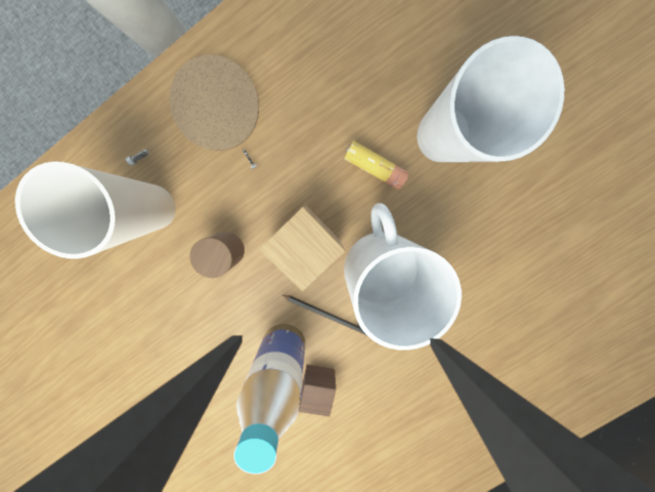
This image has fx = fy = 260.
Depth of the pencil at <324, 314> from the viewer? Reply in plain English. The pencil at <324, 314> is at a depth of 31.7 centimetres.
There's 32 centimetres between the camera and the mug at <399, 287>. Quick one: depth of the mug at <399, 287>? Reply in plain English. Relative to the camera, the mug at <399, 287> sits at a depth of 32 centimetres.
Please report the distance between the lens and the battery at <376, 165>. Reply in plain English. The camera sees the battery at <376, 165> at a depth of 27.6 centimetres.
